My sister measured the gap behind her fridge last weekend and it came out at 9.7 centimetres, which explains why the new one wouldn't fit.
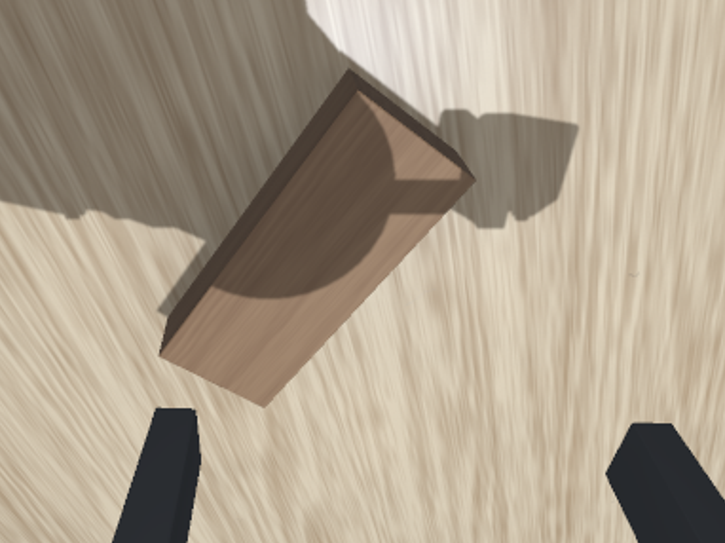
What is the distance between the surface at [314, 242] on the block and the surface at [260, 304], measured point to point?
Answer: roughly 3.1 centimetres
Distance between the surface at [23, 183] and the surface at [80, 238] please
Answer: Approximately 2.7 centimetres.
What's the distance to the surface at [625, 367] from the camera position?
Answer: Its depth is about 28.4 centimetres.
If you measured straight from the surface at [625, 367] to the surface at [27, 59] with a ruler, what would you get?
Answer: My estimate is 26.6 centimetres.
